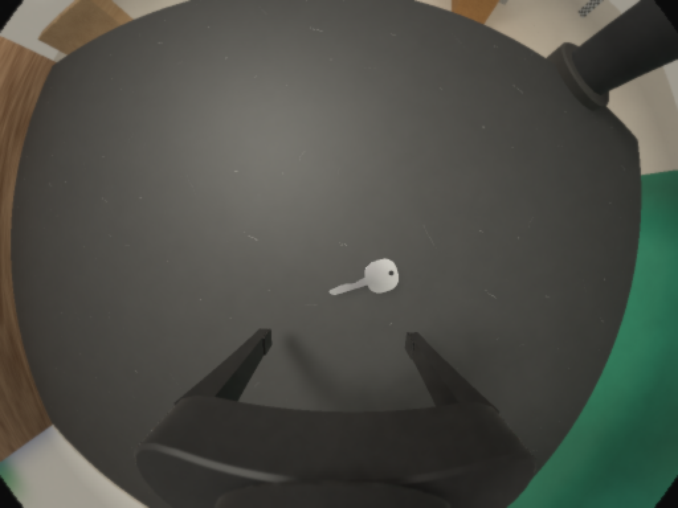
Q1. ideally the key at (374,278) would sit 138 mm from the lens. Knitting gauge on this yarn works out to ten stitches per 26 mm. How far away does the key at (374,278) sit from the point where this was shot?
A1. 177 mm

